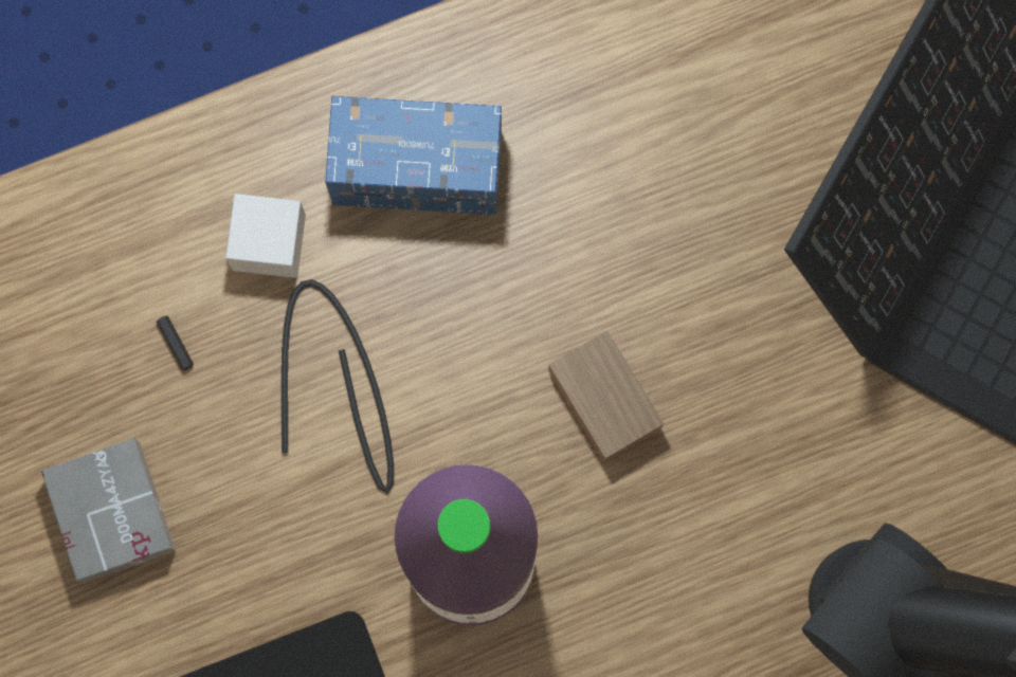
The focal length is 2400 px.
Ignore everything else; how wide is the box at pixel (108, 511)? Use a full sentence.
The true width of the box at pixel (108, 511) is 0.07 meters.
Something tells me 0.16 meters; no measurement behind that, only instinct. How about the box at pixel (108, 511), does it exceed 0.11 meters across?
nope
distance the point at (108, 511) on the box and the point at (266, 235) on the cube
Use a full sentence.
The segment joining the point at (108, 511) on the box and the point at (266, 235) on the cube has a length of 0.22 meters.
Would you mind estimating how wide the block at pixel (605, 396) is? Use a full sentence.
The width across the block at pixel (605, 396) works out to 0.05 meters.
